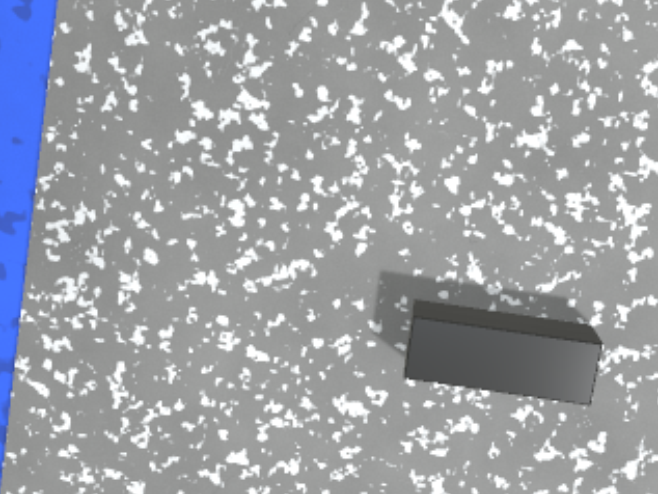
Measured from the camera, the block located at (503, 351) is 34.4 cm away.
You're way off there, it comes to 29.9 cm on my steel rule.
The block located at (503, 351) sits 29.9 cm from the camera.
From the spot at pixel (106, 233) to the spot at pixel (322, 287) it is 6.8 cm.
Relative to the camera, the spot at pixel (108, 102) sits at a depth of 32 cm.
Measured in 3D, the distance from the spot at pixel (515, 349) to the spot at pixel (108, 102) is 14.1 cm.
